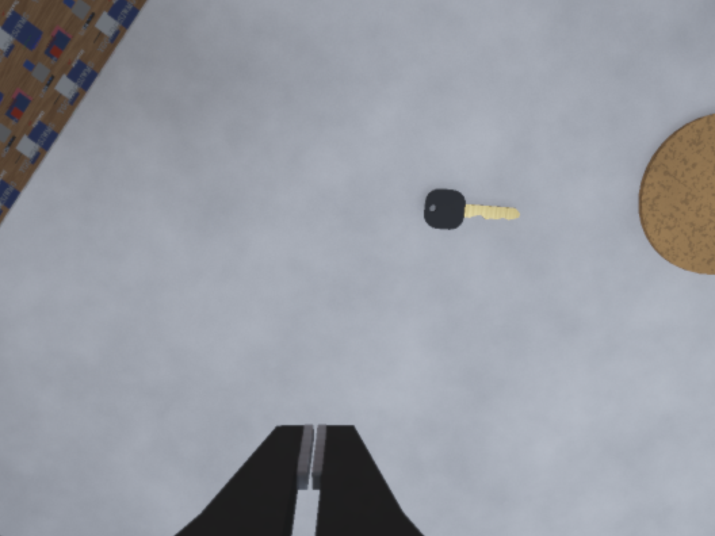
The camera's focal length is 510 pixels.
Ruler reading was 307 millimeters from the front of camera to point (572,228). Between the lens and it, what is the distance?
307 millimeters

